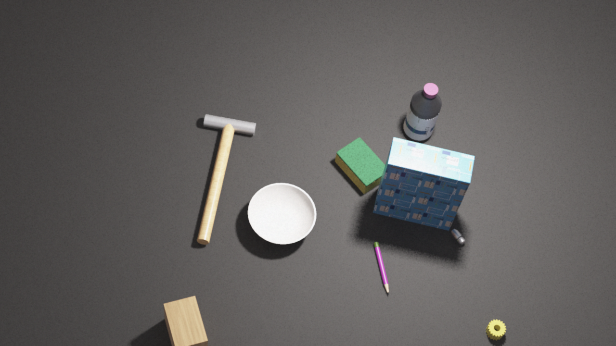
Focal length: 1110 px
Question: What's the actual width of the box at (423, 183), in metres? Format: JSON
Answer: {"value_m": 0.17}

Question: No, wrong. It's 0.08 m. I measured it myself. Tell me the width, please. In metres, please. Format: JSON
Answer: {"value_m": 0.08}

